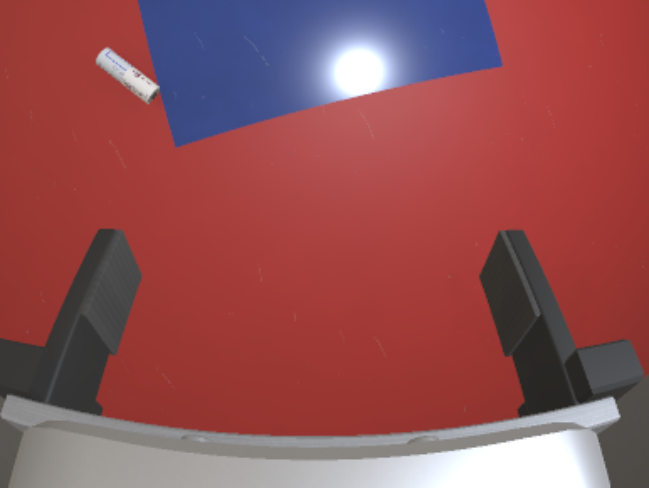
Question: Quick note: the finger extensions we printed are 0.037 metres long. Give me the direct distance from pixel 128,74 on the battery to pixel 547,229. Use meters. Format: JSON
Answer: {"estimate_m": 0.486}

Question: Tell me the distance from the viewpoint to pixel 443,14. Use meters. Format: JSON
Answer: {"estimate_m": 0.349}

